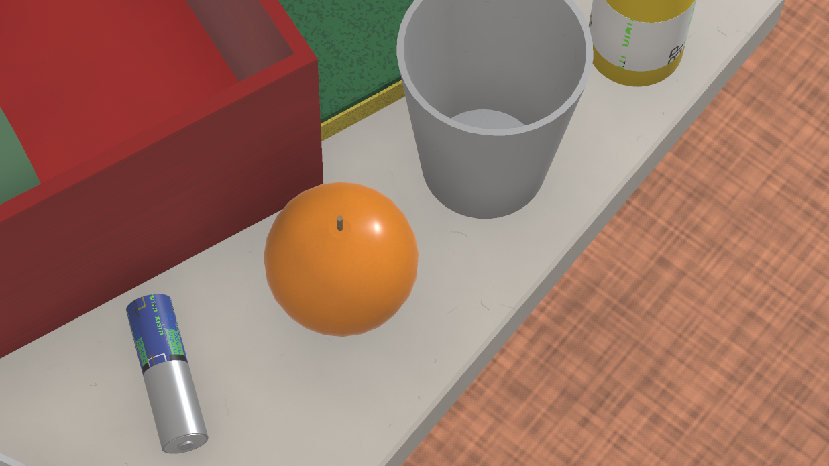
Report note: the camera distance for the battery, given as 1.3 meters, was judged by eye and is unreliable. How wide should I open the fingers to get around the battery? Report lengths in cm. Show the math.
Depth ≈ 98.1 cm
Opposite edges: (144, 379), (189, 367)
Apparent size = √((189 - 144)² + (379 - 367)²) = 47 px
Focal length ≈ 2210 px
True size = depth × apparent size / focal length = 98.1 × 47 / 2210 = 2.1 cm
